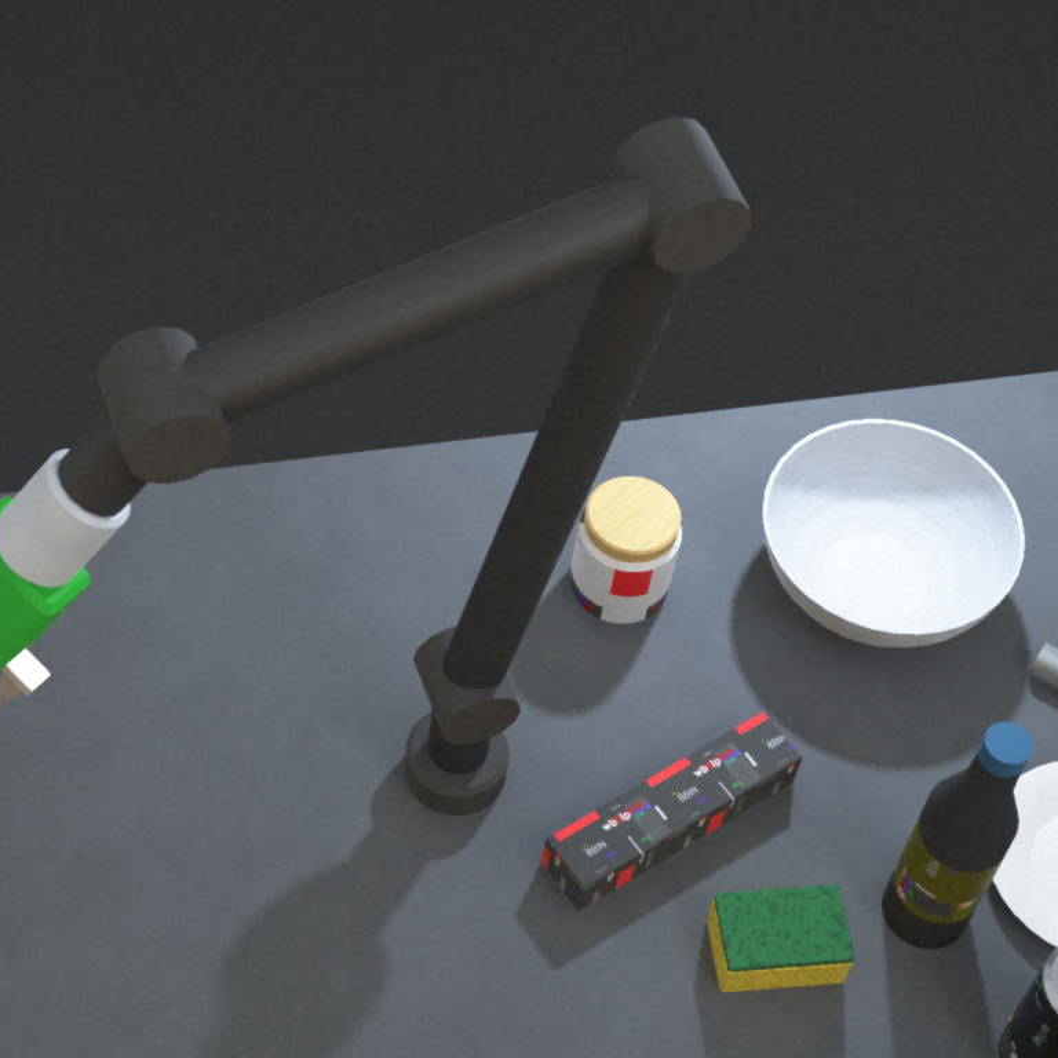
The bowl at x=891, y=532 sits 6.1 ft from the camera.
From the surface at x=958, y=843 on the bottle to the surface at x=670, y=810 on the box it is 0.7 ft.
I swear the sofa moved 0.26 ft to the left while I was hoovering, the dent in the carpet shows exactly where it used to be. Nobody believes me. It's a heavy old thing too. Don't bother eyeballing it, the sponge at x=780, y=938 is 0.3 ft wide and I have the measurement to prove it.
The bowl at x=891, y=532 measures 0.6 ft across.
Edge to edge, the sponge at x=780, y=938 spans 0.3 ft.
